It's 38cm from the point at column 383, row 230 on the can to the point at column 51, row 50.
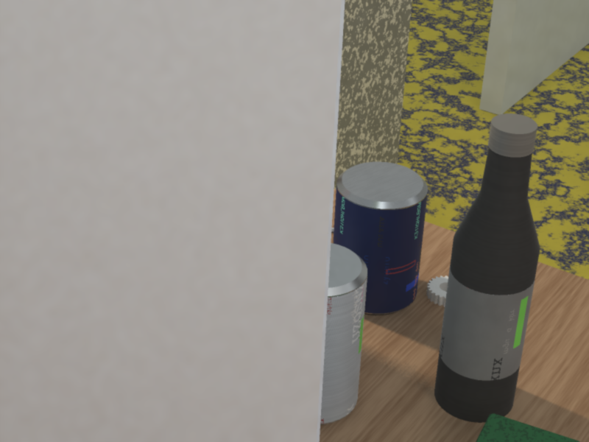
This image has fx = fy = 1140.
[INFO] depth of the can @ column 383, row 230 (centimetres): 73.7
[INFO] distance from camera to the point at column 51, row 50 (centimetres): 39.1
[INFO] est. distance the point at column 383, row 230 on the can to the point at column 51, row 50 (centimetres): 38
